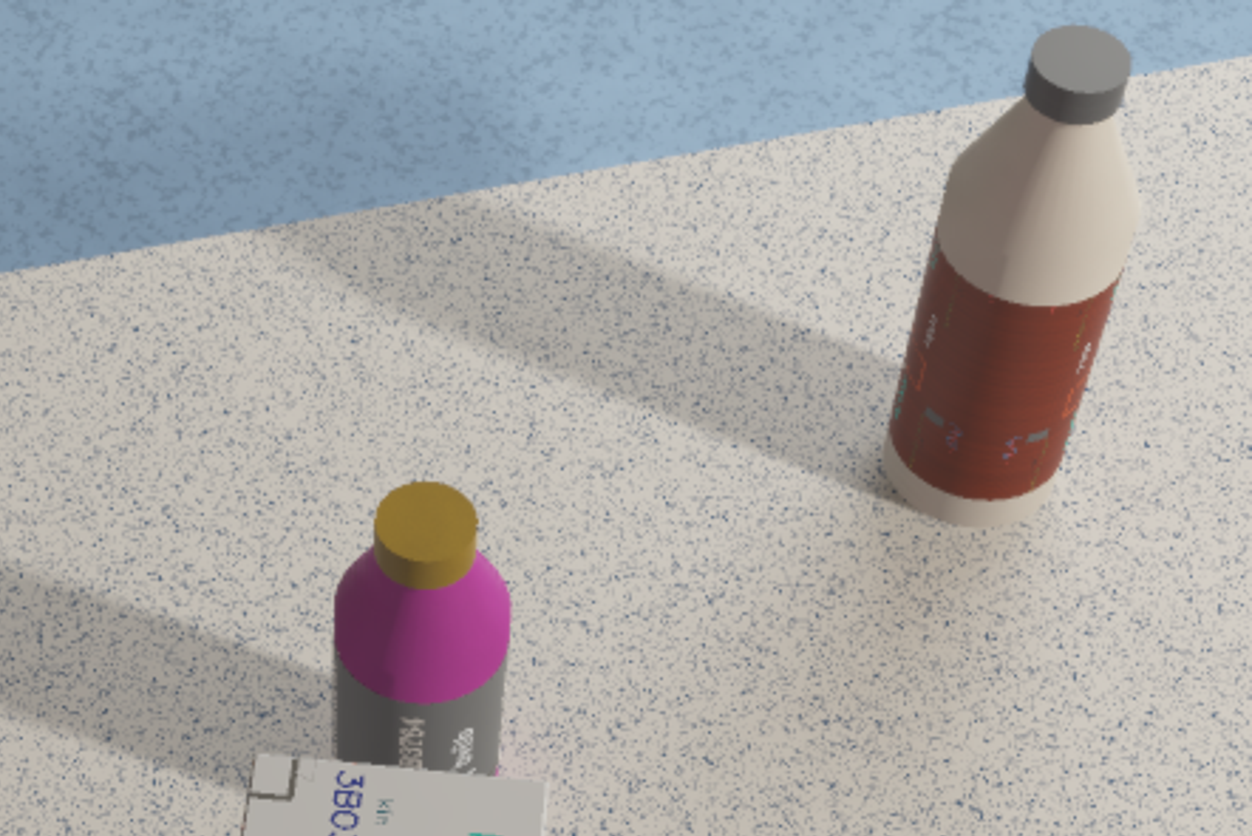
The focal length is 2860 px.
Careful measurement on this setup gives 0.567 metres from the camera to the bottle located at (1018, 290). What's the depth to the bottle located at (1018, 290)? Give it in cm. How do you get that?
Depth = 56.7 cm (given)
No estimate is needed, so the answer is 56.7 cm.
